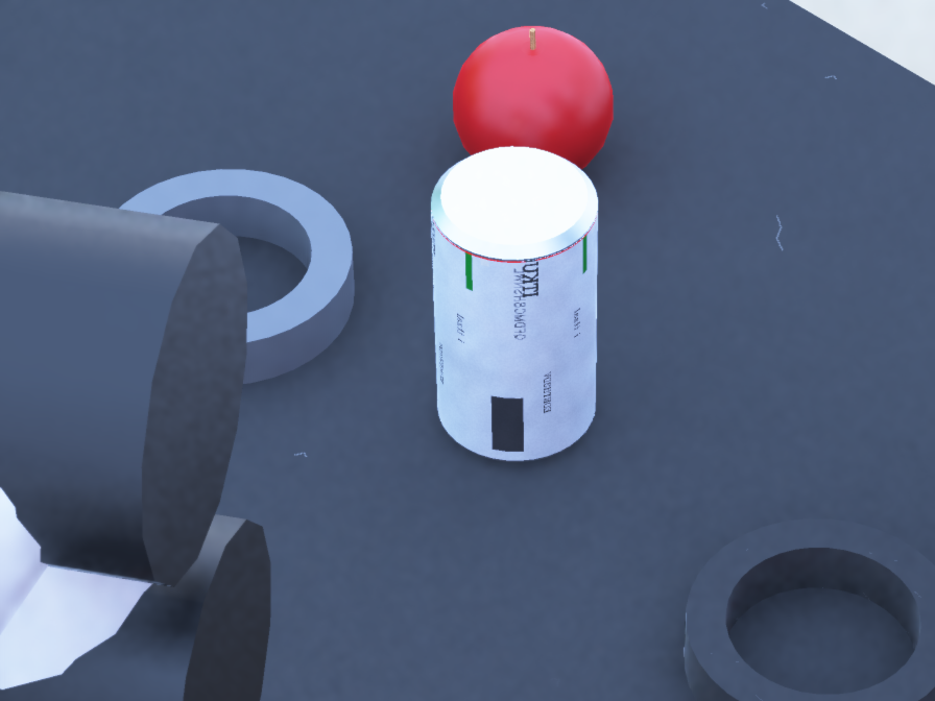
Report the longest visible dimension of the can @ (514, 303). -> 0.13 m
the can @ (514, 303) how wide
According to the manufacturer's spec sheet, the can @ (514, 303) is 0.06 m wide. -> 0.06 m
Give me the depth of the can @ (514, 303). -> 1.3 m
